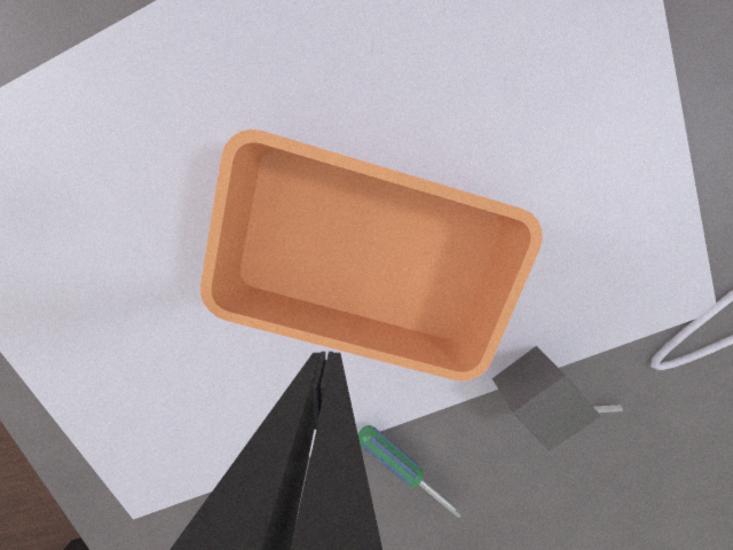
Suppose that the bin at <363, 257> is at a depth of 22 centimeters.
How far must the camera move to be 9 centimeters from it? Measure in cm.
13 centimeters.

